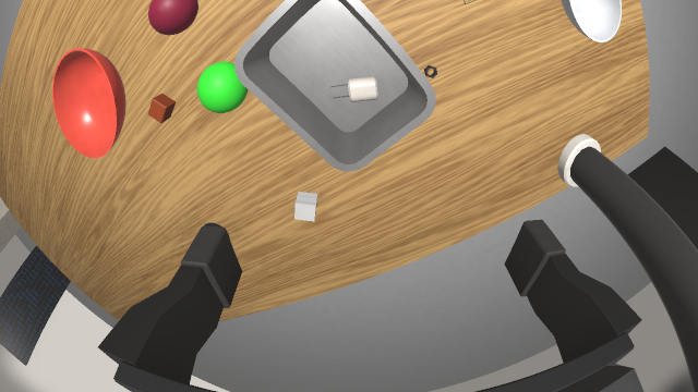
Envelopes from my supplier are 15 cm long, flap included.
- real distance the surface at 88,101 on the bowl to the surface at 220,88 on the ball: 27.9 cm.
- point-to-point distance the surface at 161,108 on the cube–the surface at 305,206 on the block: 22.6 cm.
